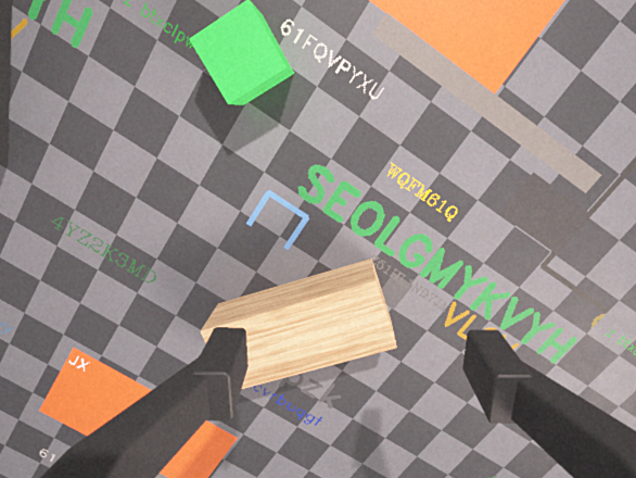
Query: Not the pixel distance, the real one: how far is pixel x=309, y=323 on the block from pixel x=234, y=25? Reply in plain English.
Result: Somewhere around 15.5 cm.
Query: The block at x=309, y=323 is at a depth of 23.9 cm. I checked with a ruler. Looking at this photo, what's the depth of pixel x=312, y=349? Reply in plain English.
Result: 24.4 cm from the camera.
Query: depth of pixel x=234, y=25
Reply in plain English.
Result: 20 cm.
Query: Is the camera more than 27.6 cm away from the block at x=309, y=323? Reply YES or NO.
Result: NO
